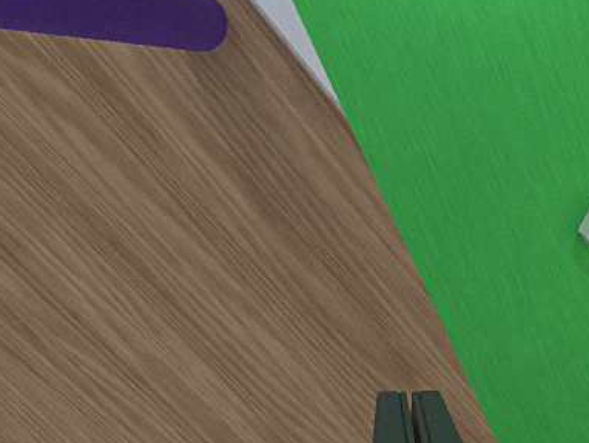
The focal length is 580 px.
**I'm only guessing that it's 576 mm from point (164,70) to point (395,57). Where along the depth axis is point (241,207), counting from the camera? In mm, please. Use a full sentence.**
Seen from the camera, point (241,207) lies at a depth of 1066 mm.

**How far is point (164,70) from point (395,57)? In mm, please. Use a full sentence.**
In the real scene, point (164,70) and point (395,57) are separated by 817 mm, point to point.

